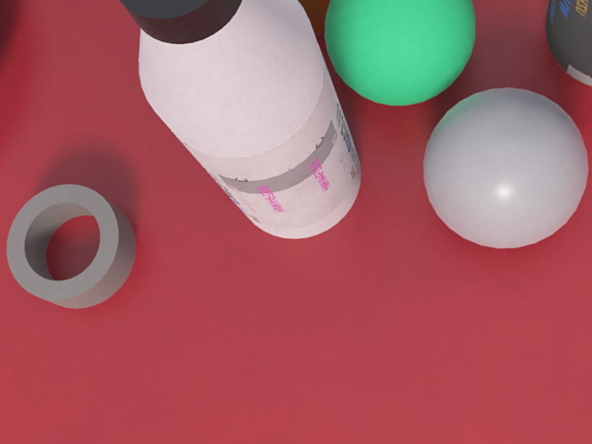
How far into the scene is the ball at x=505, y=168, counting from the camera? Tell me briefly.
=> 29 cm from the camera.
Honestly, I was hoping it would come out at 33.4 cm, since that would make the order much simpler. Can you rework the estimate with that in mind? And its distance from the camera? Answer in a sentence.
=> It's roughly 29 cm from the lens.
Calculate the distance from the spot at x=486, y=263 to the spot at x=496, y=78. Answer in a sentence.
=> They're about 7.6 cm apart.
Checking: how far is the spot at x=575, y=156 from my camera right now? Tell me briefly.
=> About 29.6 cm.
